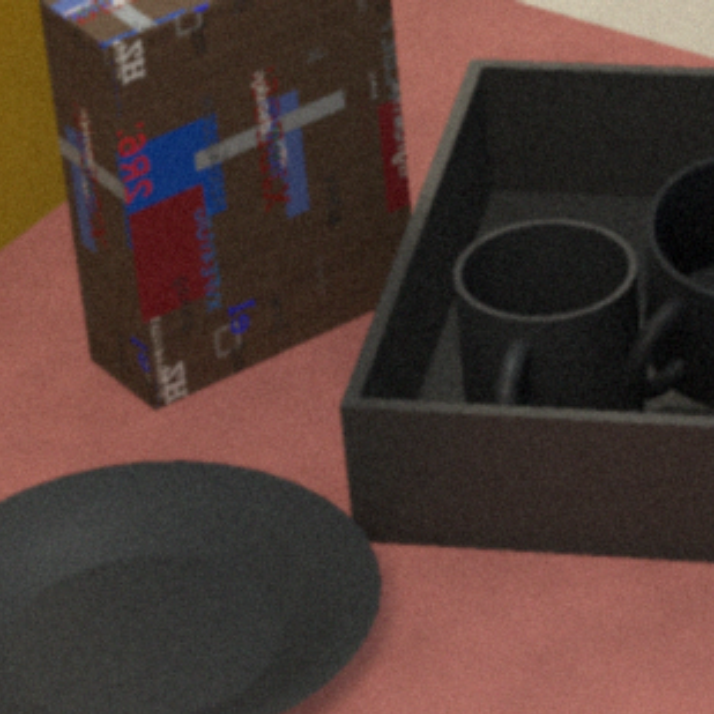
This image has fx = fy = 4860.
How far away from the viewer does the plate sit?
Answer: 7.1 ft.
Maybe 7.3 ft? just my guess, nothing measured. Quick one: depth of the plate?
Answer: 7.1 ft.
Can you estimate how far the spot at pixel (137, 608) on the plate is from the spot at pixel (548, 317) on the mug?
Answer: 0.7 ft.
